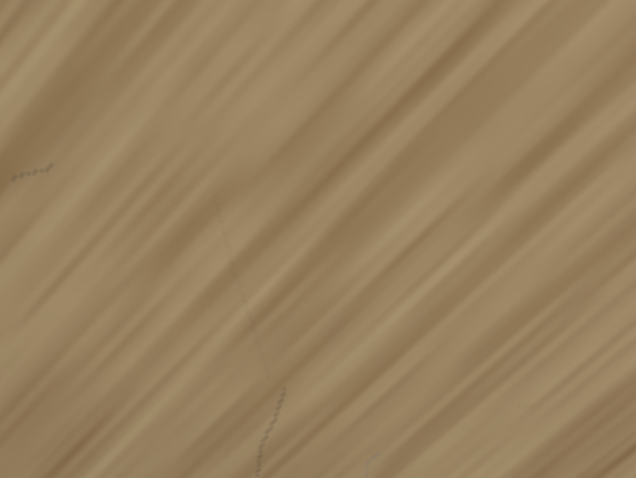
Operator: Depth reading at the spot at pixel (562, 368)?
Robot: 14 centimetres.
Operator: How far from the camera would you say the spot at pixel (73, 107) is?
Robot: 12.2 centimetres.
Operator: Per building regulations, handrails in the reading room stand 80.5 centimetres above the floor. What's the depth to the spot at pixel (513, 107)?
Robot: 12.5 centimetres.
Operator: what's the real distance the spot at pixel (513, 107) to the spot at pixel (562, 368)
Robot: 4.4 centimetres.
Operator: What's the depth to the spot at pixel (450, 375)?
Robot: 14 centimetres.
